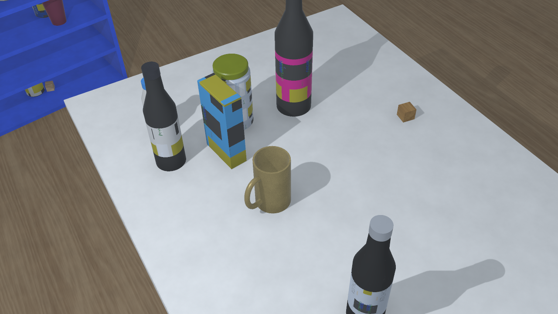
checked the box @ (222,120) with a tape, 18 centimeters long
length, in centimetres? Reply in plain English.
The true length of the box @ (222,120), not its pixel size, is 18 centimeters.
